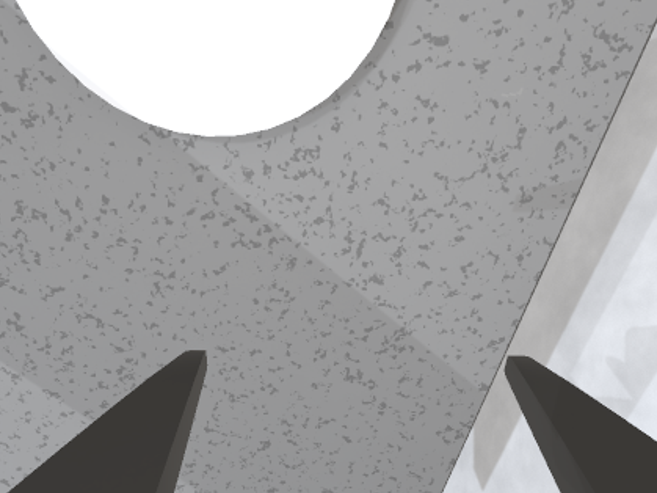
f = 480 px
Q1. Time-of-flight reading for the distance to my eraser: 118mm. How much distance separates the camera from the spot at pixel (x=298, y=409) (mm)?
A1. Roughly 176mm

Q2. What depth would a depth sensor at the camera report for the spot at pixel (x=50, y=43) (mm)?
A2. Roughly 117mm

